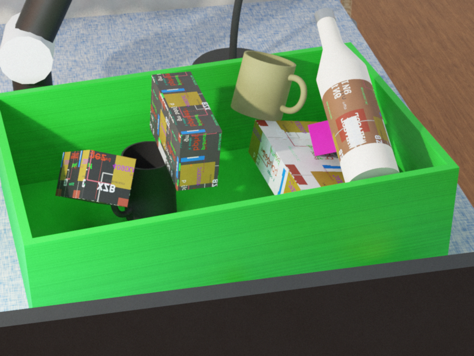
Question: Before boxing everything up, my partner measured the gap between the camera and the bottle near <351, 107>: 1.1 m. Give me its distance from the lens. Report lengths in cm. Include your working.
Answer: Distance from the camera = 110.0 cm (given)
Answer: 110.0 cm
